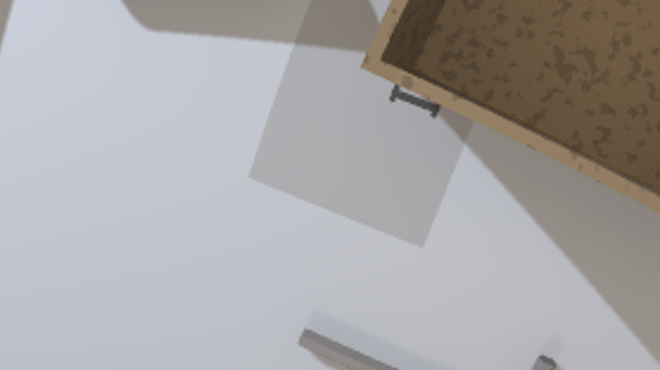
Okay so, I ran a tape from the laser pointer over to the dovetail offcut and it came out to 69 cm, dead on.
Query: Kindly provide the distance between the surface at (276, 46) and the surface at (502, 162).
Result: 7.1 cm
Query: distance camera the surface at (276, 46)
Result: 18.1 cm
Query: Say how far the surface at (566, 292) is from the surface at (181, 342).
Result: 12.1 cm
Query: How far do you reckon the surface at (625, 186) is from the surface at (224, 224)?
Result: 12.2 cm
